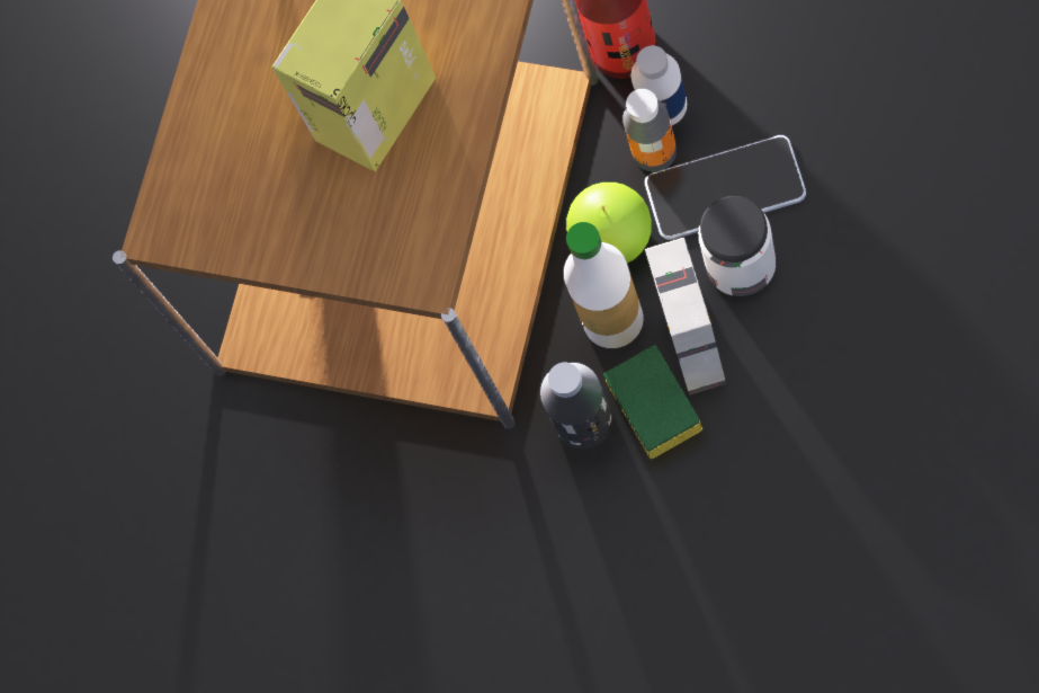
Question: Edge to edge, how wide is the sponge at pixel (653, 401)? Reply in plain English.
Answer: The width of the sponge at pixel (653, 401) is 0.06 m.

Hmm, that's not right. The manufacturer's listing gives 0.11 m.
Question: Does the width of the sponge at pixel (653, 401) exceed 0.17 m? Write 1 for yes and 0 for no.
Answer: 0

